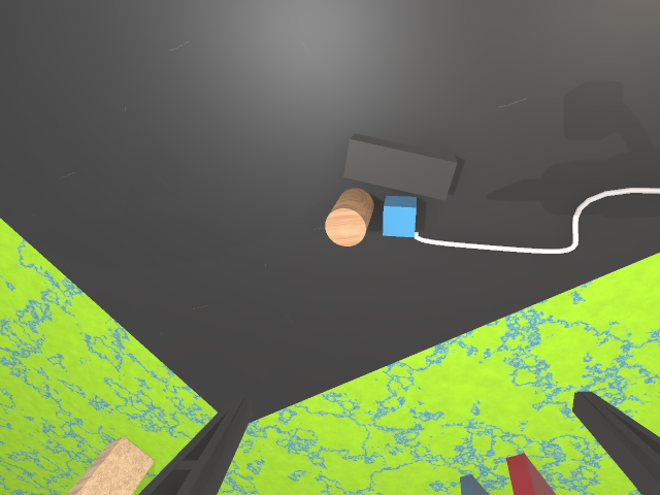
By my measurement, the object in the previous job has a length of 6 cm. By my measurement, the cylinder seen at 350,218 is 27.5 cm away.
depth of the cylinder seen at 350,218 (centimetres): 27.5
